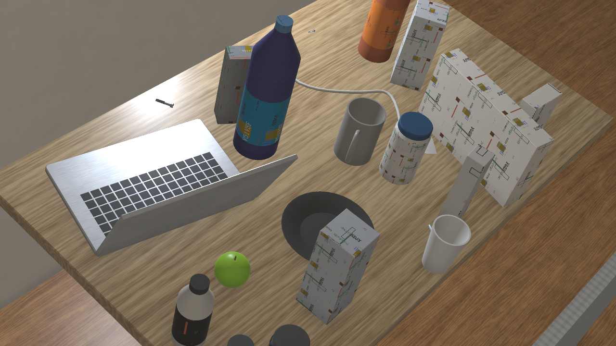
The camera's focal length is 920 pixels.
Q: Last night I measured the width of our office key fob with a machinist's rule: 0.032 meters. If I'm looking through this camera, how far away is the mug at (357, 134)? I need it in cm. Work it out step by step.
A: Actual size ≈ 7.7 cm
Opposite edges: (340, 125), (378, 137)
Apparent size = √((378 − 340)² + (137 − 125)²) = 40 px
Distance from the camera = focal length × actual size ÷ apparent size = 920 × 7.7 ÷ 40 = 177.1 cm
